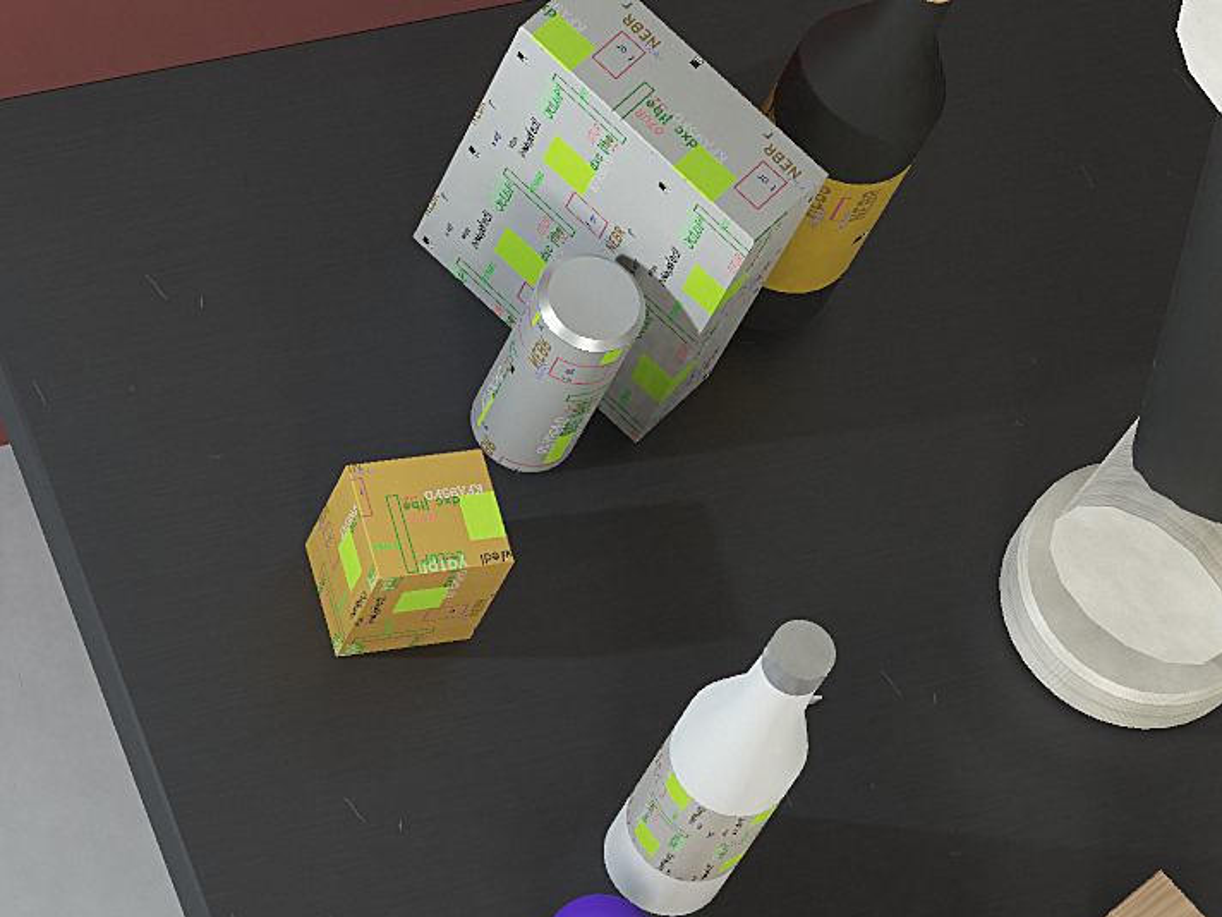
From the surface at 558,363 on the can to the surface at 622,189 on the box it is 0.09 m.
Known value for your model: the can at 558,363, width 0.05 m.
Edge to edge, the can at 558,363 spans 0.05 m.
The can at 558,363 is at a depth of 3.44 m.
